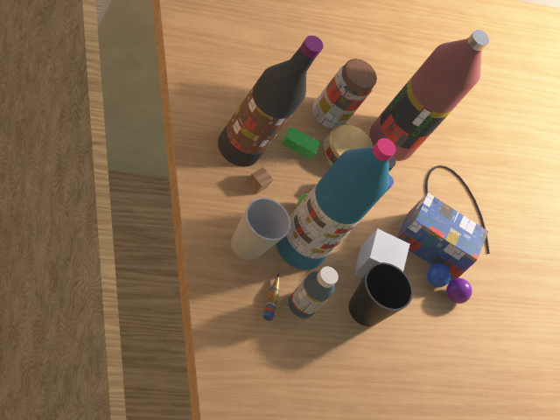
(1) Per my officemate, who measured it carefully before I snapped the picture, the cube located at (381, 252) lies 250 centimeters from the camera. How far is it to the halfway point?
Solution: 125 centimeters
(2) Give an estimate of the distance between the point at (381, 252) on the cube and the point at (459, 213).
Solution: roughly 18 centimeters
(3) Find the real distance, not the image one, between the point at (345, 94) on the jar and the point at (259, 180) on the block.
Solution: roughly 22 centimeters
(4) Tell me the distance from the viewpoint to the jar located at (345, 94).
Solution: roughly 258 centimeters
